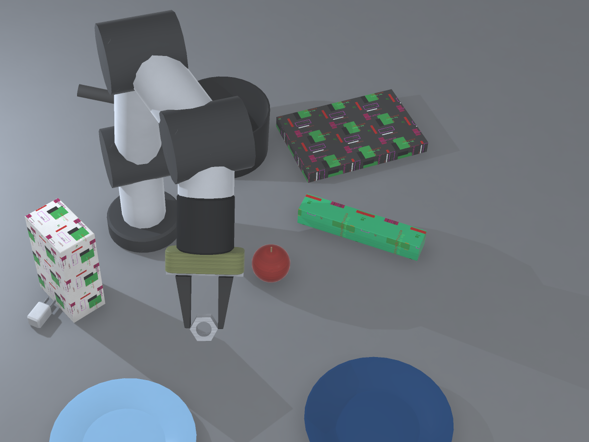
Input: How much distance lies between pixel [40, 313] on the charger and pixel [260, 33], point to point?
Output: Approx. 0.81 m.
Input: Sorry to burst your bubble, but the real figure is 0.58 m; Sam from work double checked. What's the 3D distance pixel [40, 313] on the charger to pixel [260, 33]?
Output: 0.58 m.
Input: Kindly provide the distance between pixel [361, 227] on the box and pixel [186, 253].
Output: Approx. 0.34 m.
